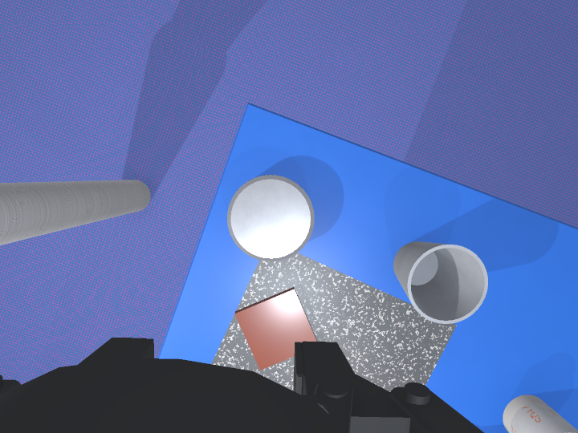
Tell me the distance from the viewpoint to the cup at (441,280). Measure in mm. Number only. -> 402
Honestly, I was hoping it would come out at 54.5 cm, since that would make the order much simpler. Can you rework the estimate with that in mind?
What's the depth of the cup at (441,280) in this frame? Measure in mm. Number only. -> 402
